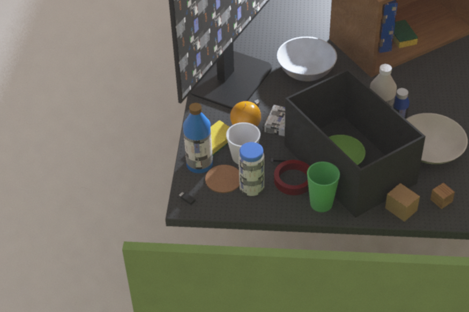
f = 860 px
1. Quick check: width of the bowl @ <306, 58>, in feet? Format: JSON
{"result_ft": 0.6}
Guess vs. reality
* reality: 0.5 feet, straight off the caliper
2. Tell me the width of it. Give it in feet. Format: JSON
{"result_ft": 0.5}
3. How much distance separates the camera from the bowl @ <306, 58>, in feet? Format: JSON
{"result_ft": 7.5}
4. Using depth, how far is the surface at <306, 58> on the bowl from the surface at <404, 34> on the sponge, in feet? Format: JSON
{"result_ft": 0.9}
